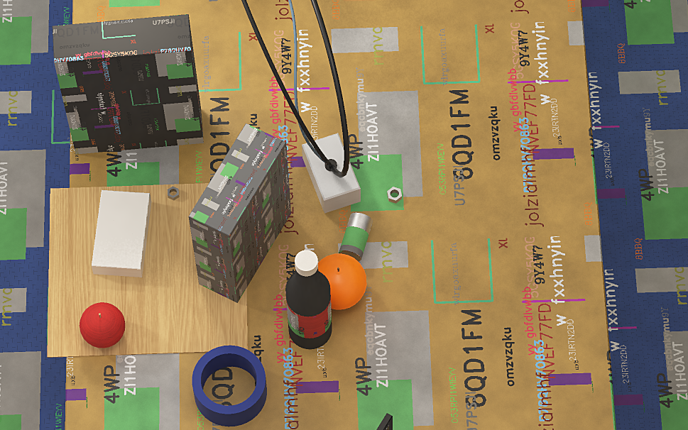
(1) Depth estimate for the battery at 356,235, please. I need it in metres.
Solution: Approximately 3.54 m.
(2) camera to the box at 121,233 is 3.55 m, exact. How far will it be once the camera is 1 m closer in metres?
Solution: 2.55 m.
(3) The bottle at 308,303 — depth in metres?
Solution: Approximately 3.37 m.
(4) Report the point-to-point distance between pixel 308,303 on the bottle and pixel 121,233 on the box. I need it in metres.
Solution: Approximately 0.33 m.
